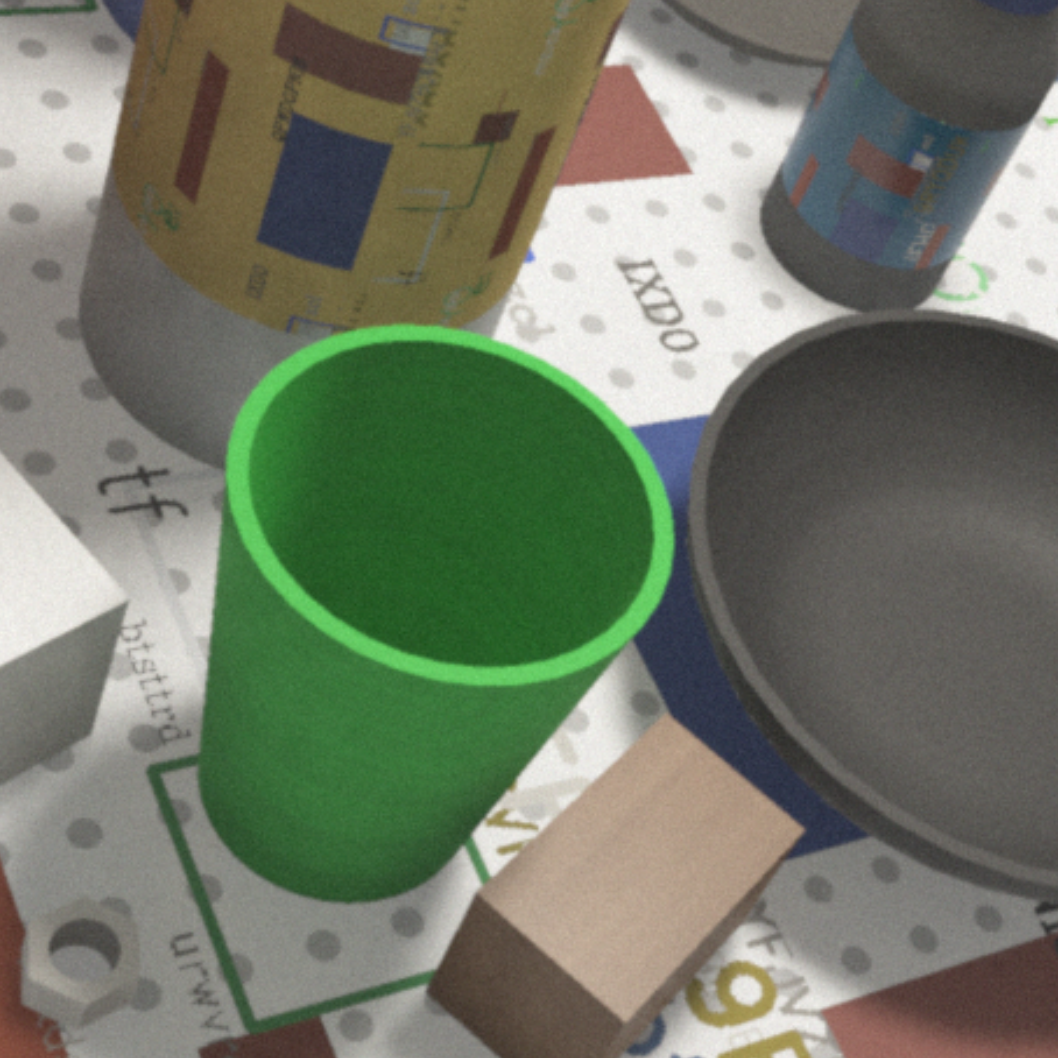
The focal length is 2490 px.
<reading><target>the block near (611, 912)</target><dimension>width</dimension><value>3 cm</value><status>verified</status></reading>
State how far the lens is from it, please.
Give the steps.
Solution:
Physical size = 3.0 cm (from the question)
Edges: (534, 837), (688, 979)
Size in the image = sqrt((688 - 534)**2 + (979 - 837)**2) = 209 px
Distance = focal length * physical size / size in the image = 2490 * 3.0 / 209 = 35.7 cm
